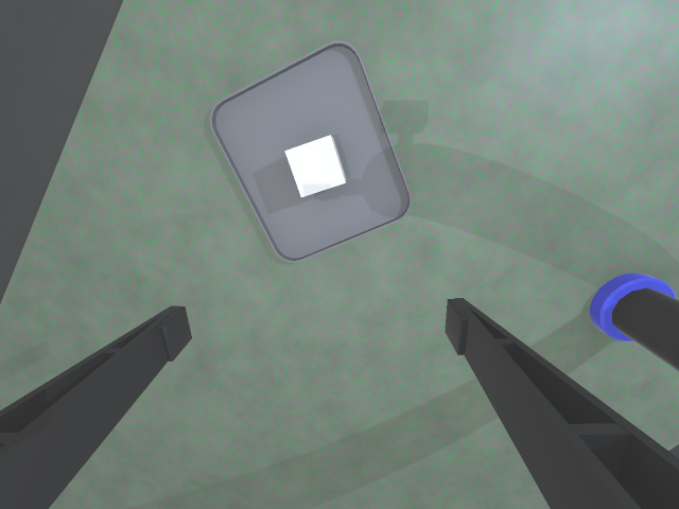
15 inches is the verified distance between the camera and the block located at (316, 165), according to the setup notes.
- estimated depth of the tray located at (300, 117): 17 inches
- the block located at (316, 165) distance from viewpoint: 15 inches
